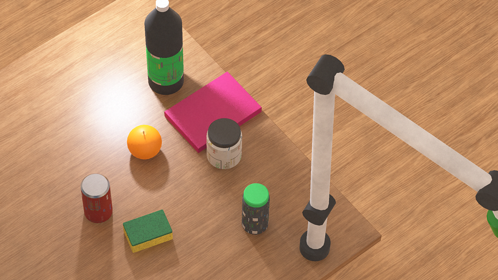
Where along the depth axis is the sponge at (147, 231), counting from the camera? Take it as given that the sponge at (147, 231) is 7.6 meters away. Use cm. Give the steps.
Distance from the camera ≈ 760.0 cm (given)
No estimate is needed, so the answer is 760.0 cm.
